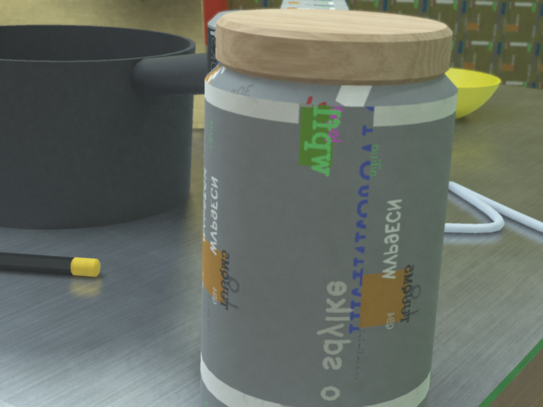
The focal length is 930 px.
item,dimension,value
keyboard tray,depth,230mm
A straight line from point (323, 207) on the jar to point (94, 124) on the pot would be 265mm long.
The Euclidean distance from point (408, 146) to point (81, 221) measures 291mm.
